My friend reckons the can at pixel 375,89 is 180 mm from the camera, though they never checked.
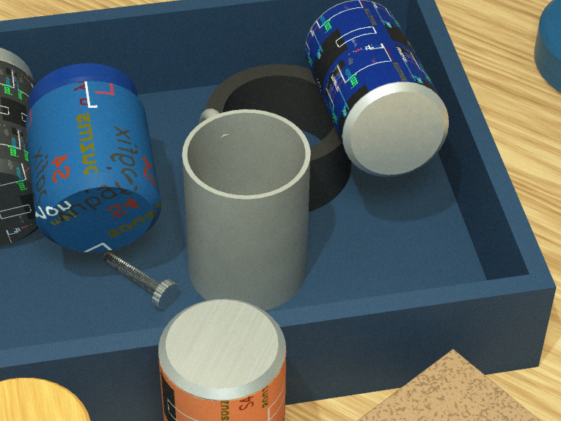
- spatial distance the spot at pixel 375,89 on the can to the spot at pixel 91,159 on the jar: 173 mm
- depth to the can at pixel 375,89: 864 mm
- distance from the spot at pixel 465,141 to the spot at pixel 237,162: 149 mm
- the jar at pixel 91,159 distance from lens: 851 mm
